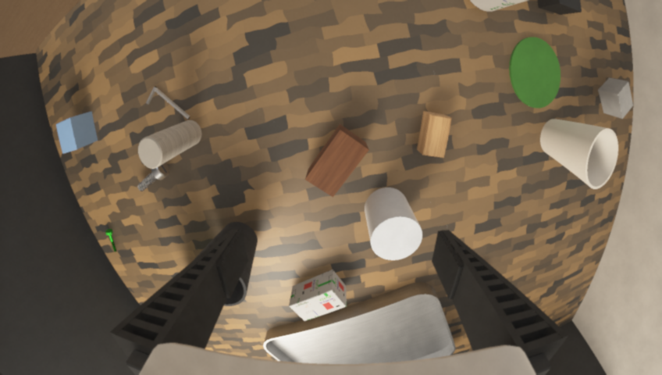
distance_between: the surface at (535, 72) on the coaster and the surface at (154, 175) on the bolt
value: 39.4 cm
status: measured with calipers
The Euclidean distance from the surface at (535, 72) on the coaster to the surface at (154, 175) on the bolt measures 39.4 cm.
